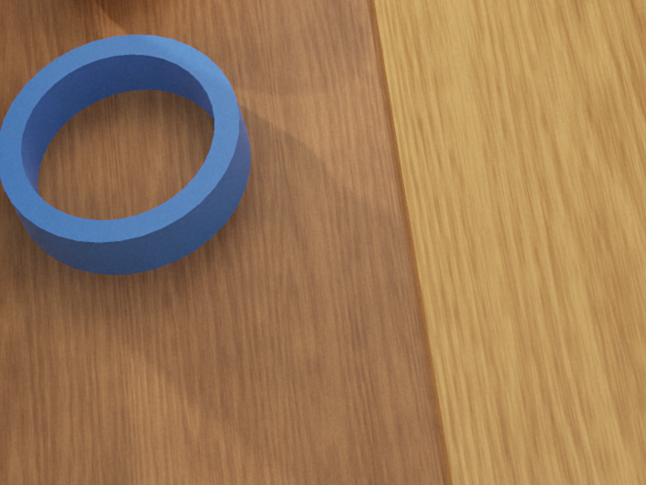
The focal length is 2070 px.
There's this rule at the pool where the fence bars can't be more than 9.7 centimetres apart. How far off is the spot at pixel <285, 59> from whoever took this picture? ~82.2 centimetres
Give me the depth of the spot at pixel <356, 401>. ~73.9 centimetres
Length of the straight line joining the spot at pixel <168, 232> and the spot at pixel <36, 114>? ~8.1 centimetres
